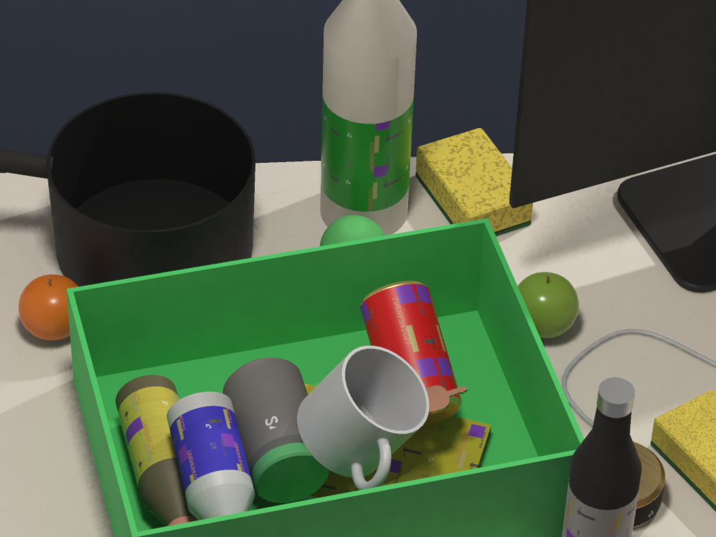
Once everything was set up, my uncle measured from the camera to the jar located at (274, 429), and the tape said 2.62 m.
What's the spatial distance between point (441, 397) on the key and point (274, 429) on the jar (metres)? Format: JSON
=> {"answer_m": 0.18}
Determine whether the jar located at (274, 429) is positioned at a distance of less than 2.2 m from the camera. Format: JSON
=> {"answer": false}
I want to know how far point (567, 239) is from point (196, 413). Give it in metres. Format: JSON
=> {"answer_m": 0.57}
